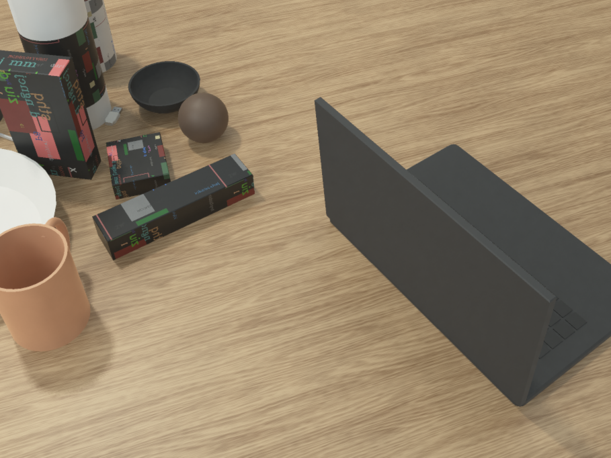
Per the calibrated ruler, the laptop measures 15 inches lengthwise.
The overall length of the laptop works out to 15 inches.
